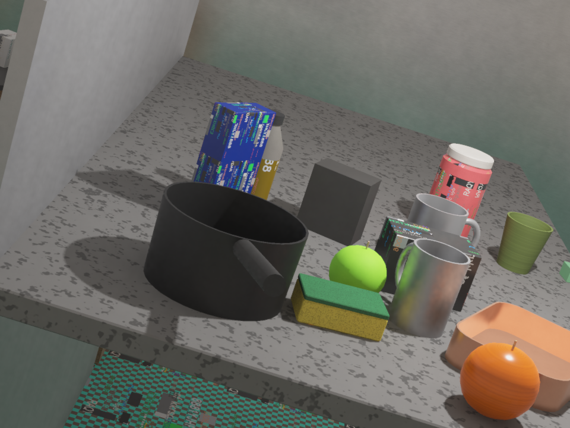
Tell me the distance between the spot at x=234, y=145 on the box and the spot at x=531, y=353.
roughly 0.46 m

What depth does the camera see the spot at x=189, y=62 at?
roughly 2.49 m

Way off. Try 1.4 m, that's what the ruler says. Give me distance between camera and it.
1.4 m

